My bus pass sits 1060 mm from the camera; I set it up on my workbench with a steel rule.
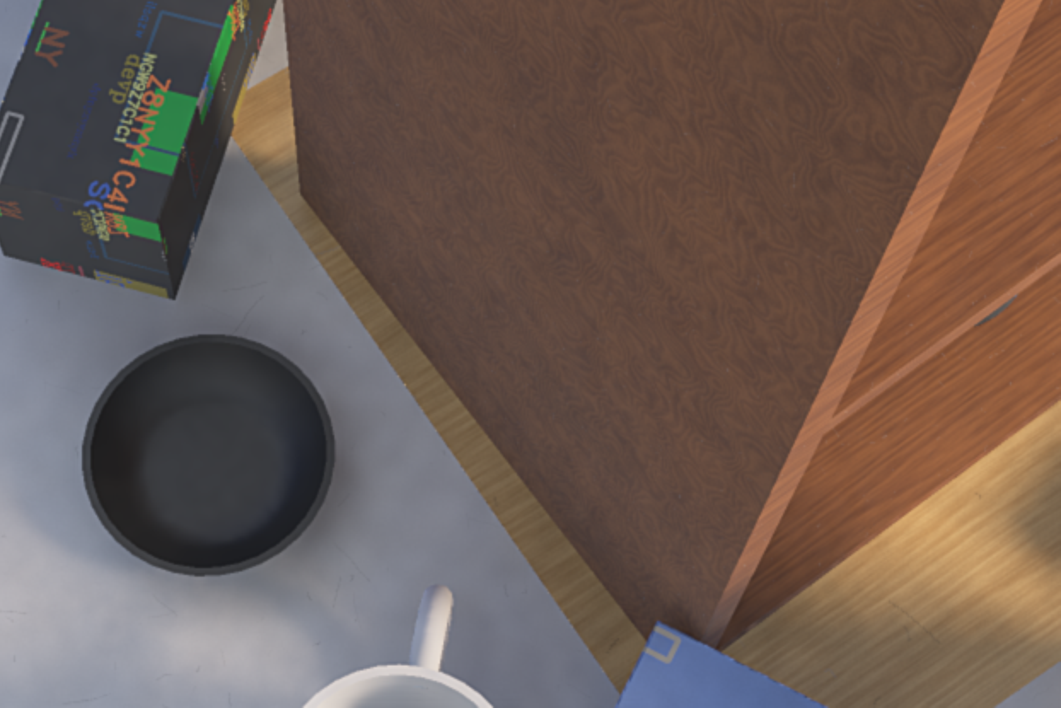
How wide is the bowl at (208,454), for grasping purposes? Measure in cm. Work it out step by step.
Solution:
Distance from the camera ≈ 85.2 cm
Endpoints: (82, 455), (333, 455)
Apparent size = 333 - 82 = 251 px
Focal length ≈ 2400 px
Real size = distance from the camera * apparent size / focal length = 85.2 * 251 / 2400 = 8.9 cm
